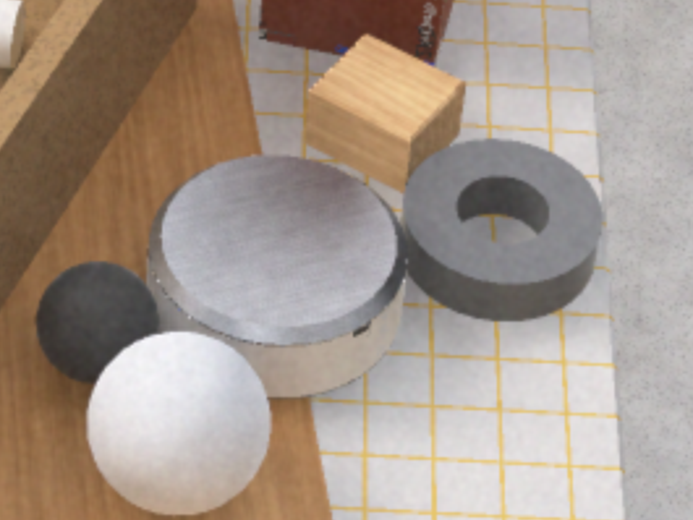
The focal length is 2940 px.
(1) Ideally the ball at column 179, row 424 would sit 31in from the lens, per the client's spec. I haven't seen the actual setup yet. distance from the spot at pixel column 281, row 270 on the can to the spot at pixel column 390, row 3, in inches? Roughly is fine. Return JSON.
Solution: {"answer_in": 6}
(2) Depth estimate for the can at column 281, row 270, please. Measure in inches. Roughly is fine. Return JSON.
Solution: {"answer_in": 37}
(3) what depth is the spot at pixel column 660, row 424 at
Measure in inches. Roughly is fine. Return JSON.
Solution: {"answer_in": 87}
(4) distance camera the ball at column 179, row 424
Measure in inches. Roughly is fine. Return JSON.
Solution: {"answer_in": 35}
